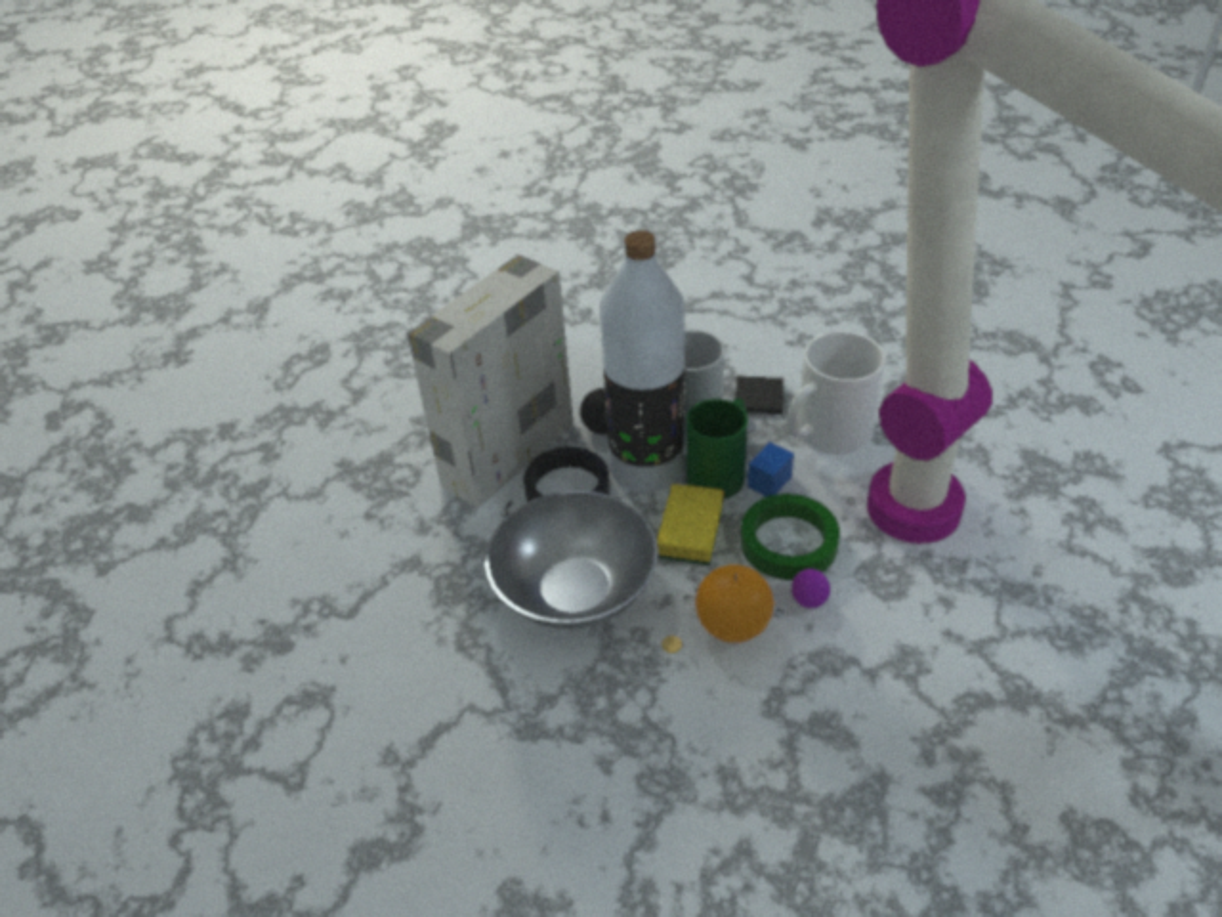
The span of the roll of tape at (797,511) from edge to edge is 10.3 cm.
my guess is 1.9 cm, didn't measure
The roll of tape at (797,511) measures 10.3 cm across.
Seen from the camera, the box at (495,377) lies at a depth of 117.6 cm.
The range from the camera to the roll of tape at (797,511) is 121.2 cm.
